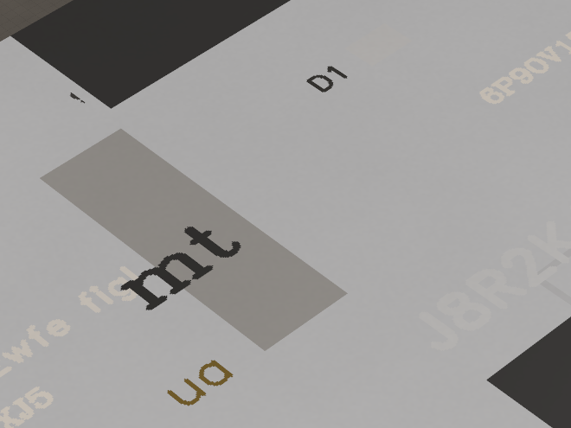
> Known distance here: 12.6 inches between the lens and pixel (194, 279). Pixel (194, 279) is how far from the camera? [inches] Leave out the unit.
12.6
